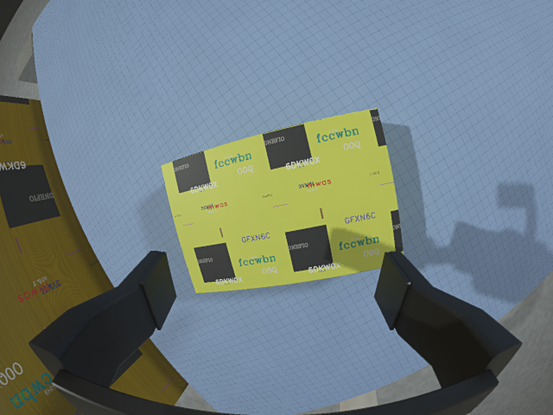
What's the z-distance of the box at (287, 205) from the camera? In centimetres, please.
17.8 cm
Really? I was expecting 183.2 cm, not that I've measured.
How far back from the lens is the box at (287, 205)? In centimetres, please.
17.8 cm
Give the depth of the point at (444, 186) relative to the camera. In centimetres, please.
20 cm
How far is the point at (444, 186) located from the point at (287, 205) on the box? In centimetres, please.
15.3 cm
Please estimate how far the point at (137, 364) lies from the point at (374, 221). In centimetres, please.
59.1 cm
